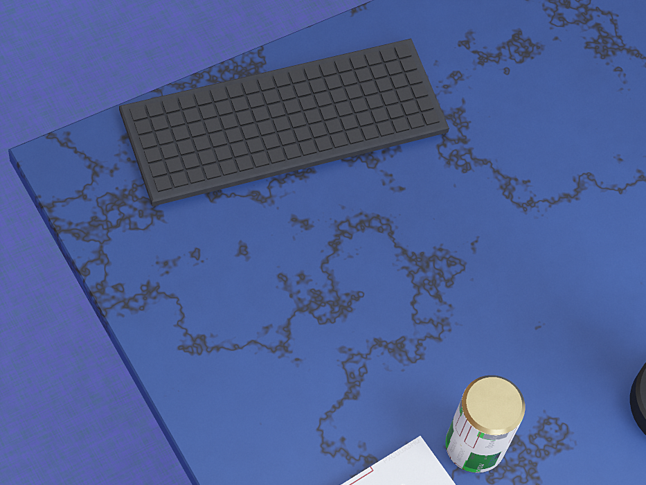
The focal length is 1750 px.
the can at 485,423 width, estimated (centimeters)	6
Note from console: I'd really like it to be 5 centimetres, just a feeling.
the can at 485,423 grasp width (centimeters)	6
